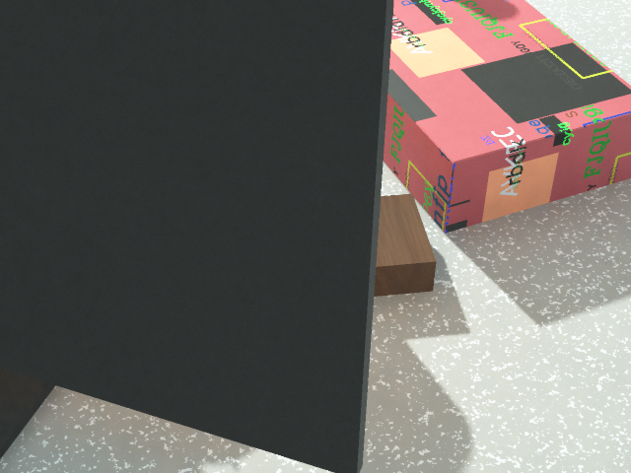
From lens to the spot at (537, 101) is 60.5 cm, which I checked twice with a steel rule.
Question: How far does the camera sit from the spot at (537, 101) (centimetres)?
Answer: 60.5 cm.

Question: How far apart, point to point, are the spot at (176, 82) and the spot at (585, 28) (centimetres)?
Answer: 51.6 cm.

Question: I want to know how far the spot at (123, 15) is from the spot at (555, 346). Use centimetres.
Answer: 30.3 cm.

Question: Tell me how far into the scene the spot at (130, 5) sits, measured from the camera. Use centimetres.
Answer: 30.1 cm.

